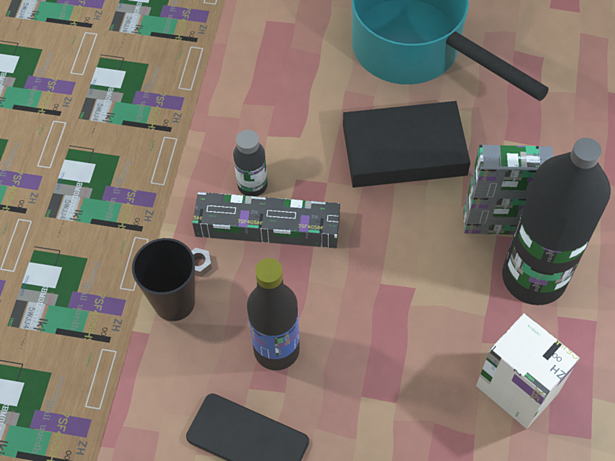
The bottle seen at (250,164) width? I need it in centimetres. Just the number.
4.1

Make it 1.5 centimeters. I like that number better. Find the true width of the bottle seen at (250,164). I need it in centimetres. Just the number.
4.1

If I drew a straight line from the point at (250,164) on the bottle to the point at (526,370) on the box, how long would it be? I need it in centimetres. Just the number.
45.4

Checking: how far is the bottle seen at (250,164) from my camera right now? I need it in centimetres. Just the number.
137.6

